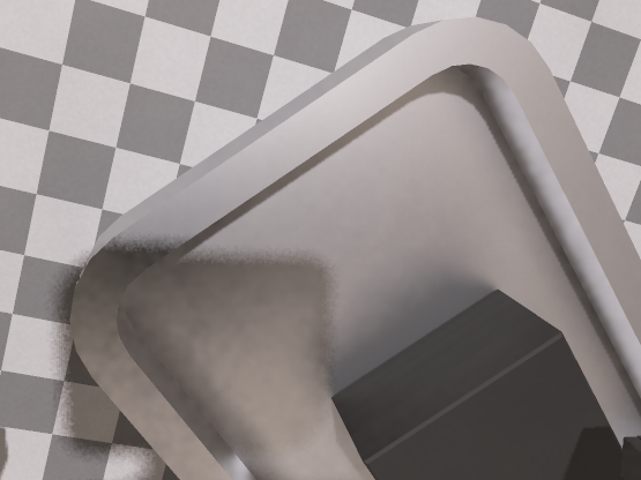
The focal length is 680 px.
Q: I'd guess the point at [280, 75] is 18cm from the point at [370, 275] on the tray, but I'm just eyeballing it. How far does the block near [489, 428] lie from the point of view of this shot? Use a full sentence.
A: The depth of the block near [489, 428] is 12cm.
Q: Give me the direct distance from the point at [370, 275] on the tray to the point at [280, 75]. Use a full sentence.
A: The straight-line distance between the point at [370, 275] on the tray and the point at [280, 75] is 4.2cm.
